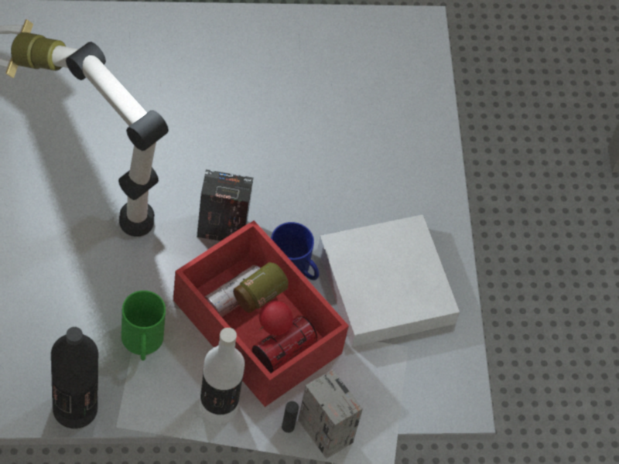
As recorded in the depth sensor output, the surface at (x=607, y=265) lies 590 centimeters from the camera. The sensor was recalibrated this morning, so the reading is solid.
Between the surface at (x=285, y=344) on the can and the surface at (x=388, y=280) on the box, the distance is 31 centimeters.
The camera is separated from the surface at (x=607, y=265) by 590 centimeters.
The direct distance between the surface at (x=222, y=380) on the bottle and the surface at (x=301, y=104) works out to 94 centimeters.
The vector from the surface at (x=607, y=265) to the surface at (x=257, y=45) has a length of 154 centimeters.
